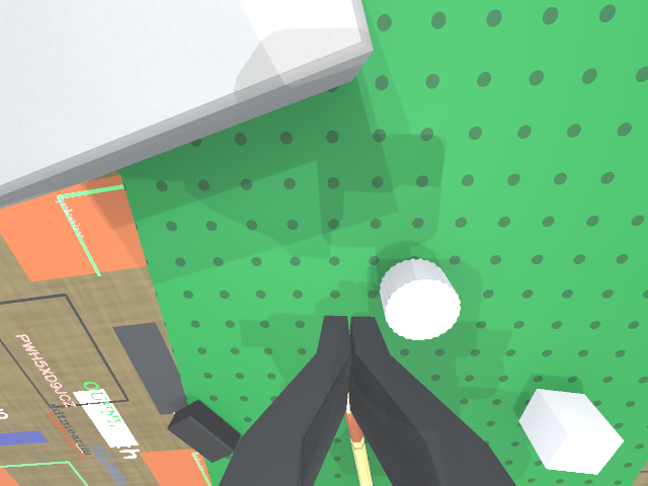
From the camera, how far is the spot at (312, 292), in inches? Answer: 5.9
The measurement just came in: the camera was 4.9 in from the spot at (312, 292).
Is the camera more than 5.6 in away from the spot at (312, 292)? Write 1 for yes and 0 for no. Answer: 0
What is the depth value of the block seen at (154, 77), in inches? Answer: 1.5
